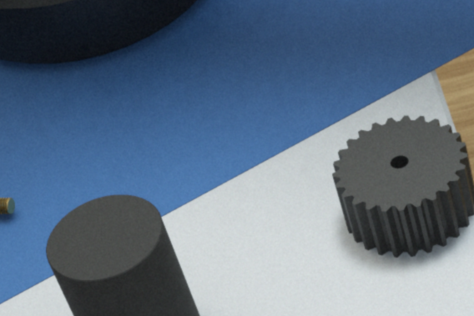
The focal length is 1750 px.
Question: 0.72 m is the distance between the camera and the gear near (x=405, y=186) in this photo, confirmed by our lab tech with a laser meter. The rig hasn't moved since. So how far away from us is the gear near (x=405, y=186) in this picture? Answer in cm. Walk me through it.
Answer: Depth ≈ 72.0 cm (as stated)
No estimate is needed, so the answer is 72.0 cm.
